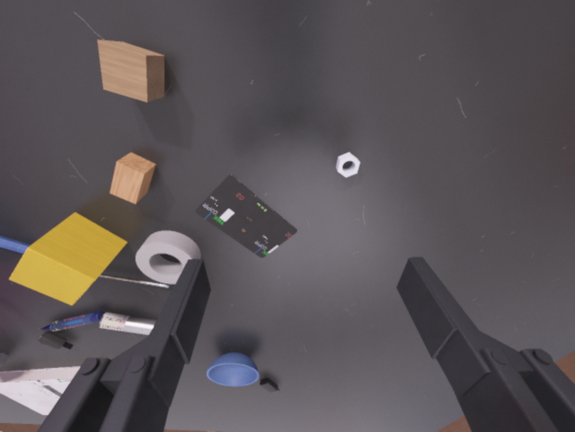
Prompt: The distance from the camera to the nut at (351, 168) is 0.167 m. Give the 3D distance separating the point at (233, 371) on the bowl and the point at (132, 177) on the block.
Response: I get 0.303 m.

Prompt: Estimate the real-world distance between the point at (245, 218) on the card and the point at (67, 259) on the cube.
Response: Straight line: 0.127 m.

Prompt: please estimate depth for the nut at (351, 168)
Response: Depth: 0.167 m.

